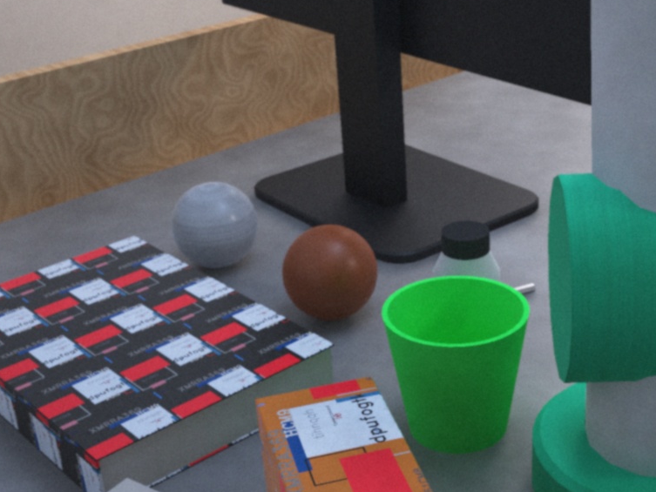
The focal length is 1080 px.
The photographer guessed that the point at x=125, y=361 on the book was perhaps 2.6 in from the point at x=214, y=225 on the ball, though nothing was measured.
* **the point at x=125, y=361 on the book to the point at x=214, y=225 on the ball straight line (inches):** 6.9
